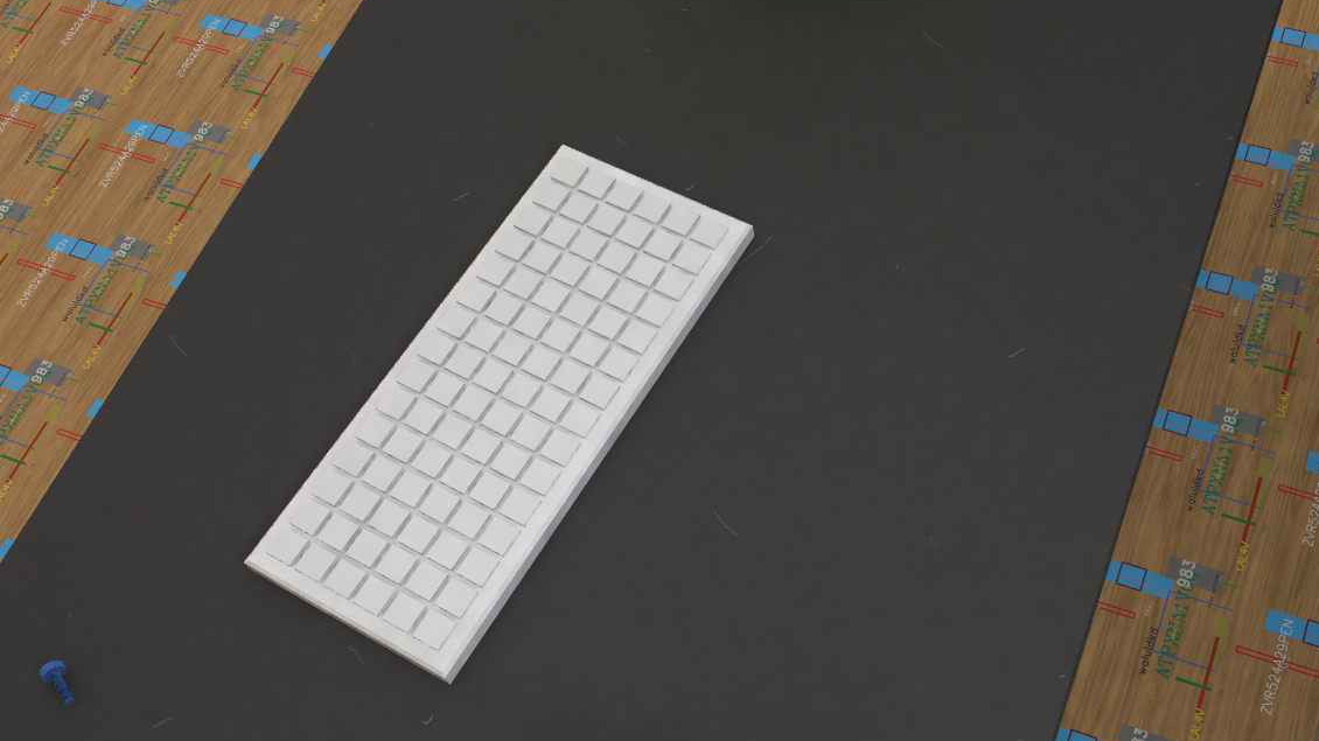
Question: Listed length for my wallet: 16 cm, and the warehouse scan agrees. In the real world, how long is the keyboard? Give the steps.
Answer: Distance from the camera ≈ 79.4 cm
Opposite edges: (346, 624), (647, 180)
Size in the image = √((647 - 346)² + (624 - 180)²) = 536 px
Focal length ≈ 1480 px
Real size = distance from the camera × size in the image / focal length = 79.4 × 536 / 1480 = 28.8 cm
